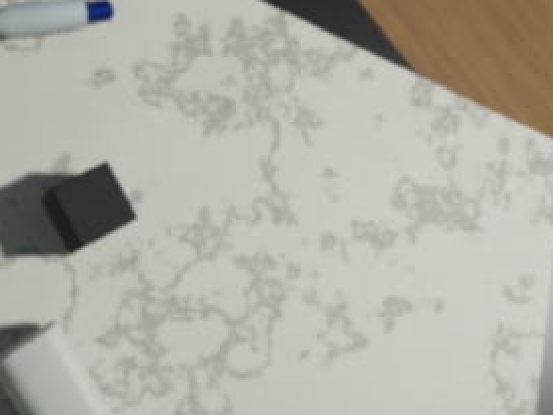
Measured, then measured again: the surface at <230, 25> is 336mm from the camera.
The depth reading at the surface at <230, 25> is 336mm.
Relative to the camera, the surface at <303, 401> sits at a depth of 318mm.
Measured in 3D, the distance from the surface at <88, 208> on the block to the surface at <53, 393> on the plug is 73mm.
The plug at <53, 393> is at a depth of 241mm.
